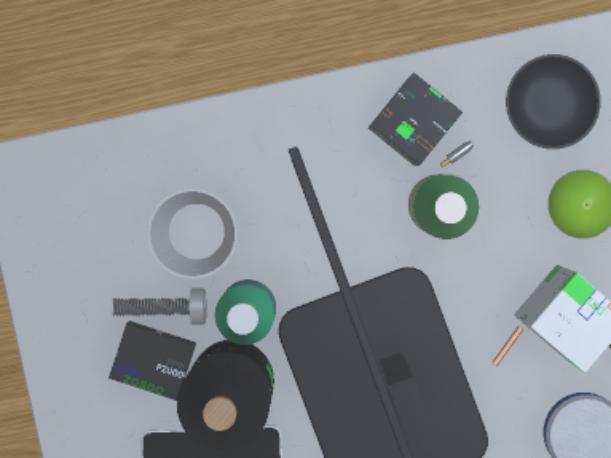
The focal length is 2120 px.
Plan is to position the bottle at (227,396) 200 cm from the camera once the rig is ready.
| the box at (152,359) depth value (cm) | 220 |
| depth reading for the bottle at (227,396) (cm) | 195 |
